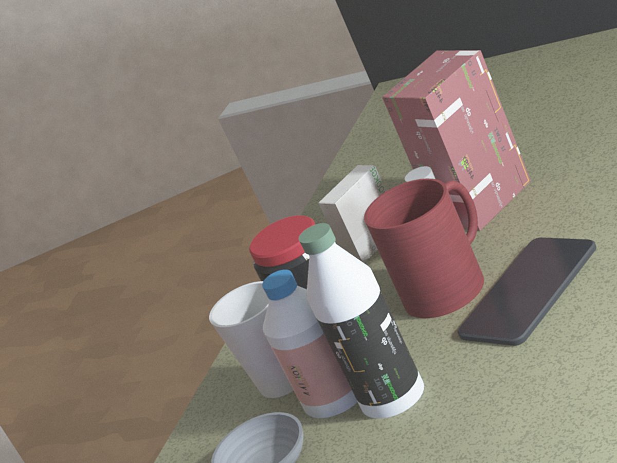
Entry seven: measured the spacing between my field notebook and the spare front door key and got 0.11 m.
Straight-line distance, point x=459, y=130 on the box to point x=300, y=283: 0.23 m.
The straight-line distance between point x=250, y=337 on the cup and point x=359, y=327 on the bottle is 0.15 m.
